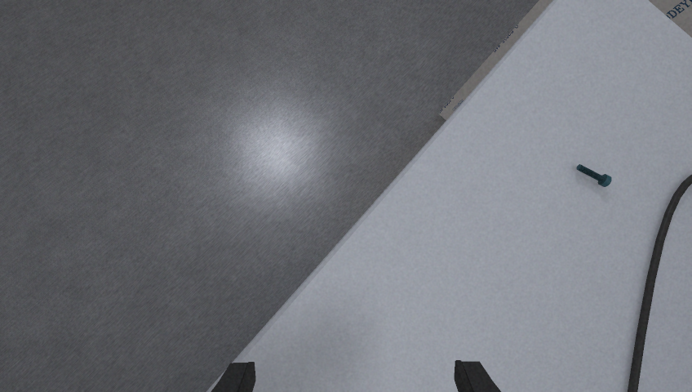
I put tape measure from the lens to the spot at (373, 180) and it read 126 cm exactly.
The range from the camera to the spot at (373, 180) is 126 cm.
